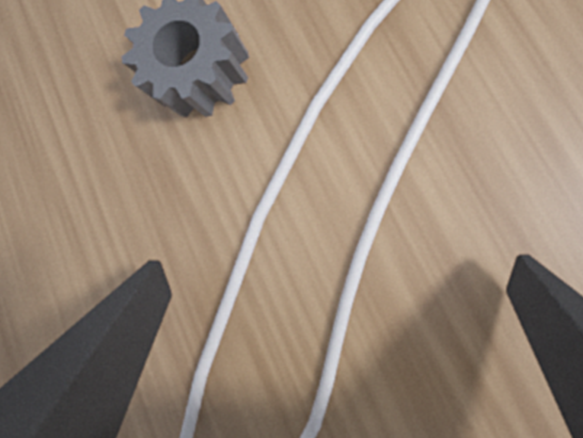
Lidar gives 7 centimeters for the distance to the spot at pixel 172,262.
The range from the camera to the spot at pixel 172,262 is 7 centimeters.
